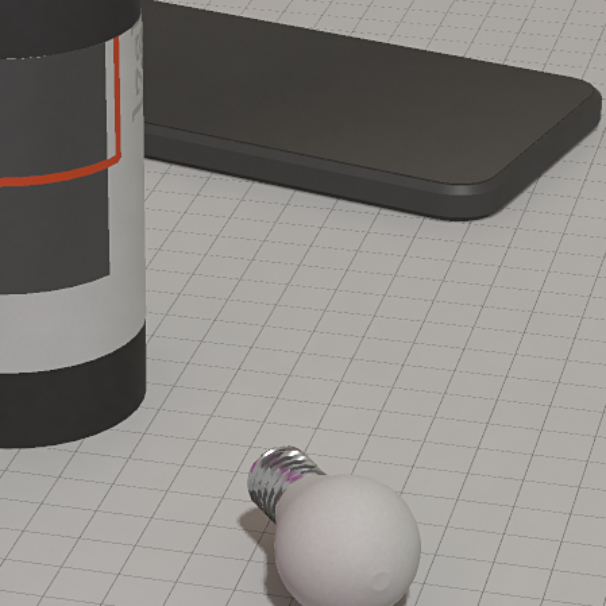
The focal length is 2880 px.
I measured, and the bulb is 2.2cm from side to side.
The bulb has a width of 2.2cm.
